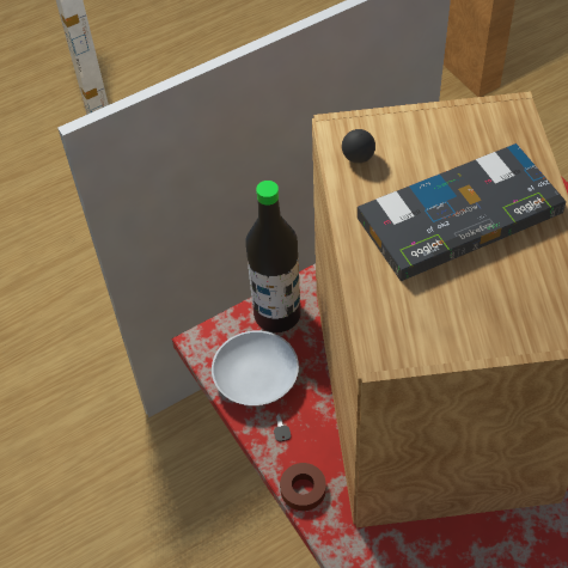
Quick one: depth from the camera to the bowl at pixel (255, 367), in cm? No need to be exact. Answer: 158
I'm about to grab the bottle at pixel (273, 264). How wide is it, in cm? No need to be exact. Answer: 7
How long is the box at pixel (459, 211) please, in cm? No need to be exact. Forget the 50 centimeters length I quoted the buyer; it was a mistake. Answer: 23
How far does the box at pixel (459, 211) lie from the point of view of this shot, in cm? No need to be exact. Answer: 121
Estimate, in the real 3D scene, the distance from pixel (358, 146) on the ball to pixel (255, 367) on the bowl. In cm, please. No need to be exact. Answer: 46
